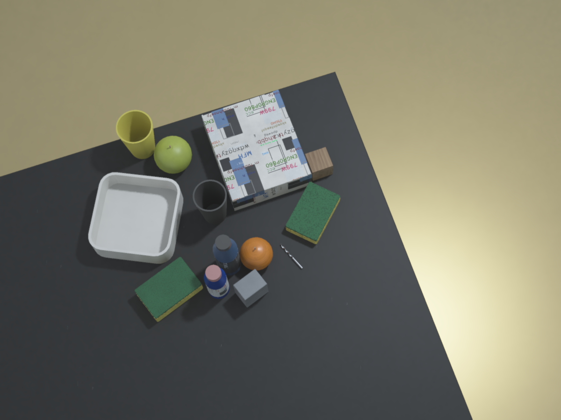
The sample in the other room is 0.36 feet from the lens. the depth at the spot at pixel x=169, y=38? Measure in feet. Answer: roughly 9.8 feet
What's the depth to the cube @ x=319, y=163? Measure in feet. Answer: roughly 6.8 feet
